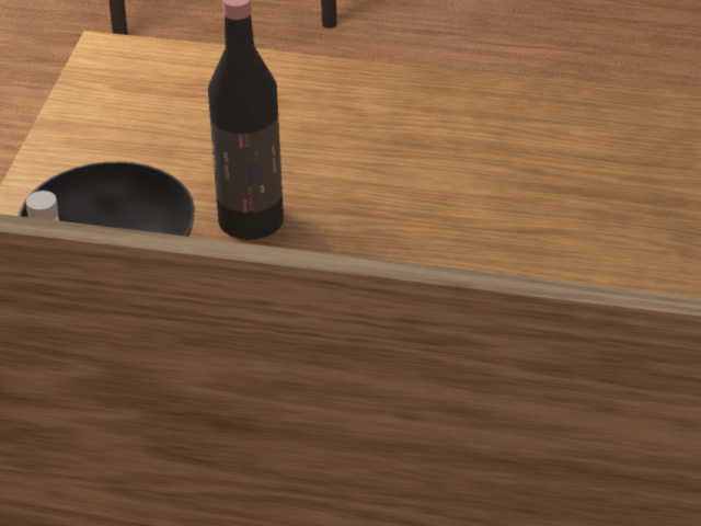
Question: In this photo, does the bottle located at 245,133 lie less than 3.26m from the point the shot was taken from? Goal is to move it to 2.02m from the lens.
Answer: Yes.

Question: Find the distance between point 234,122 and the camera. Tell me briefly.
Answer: Estimated at 2.35m.

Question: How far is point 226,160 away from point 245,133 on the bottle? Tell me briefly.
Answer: Around 0.05m, point to point.

